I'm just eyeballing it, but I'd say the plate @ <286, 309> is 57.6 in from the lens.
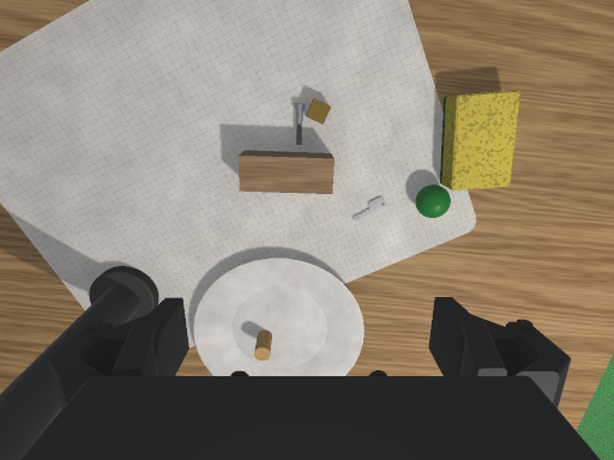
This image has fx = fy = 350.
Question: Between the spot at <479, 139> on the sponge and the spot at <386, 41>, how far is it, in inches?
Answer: Roughly 6.2 in

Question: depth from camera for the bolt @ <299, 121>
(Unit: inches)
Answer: Roughly 16.9 in

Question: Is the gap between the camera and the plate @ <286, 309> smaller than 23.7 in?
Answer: Yes

